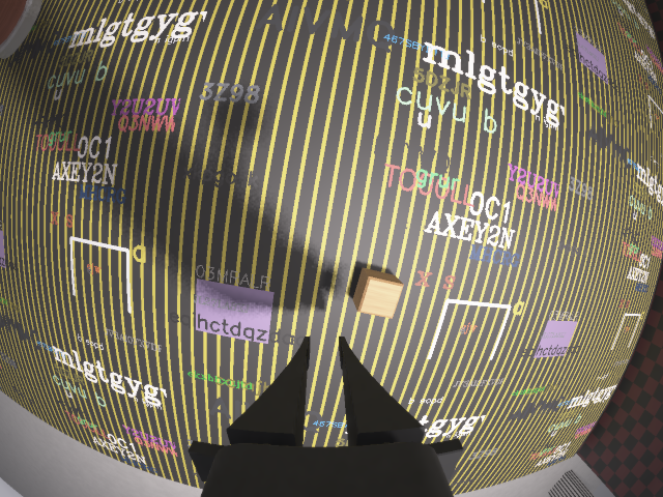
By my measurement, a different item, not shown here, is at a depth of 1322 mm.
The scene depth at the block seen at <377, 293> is 177 mm.
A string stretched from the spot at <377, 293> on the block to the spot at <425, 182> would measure 83 mm.
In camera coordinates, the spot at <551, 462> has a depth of 290 mm.
